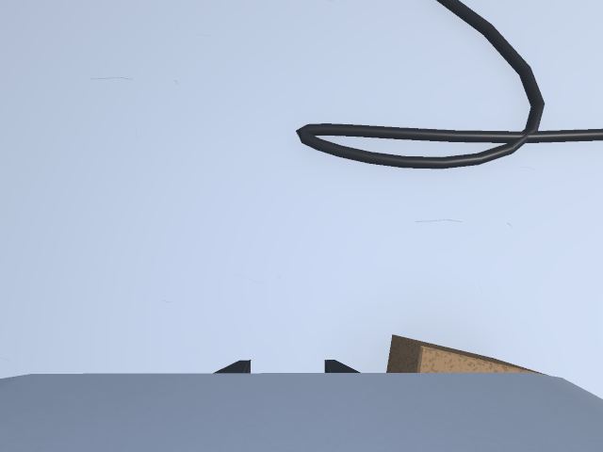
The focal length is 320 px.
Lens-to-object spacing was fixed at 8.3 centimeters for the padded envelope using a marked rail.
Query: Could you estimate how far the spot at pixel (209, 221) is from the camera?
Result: About 16.7 centimeters
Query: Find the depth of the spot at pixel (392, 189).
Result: About 17.2 centimeters
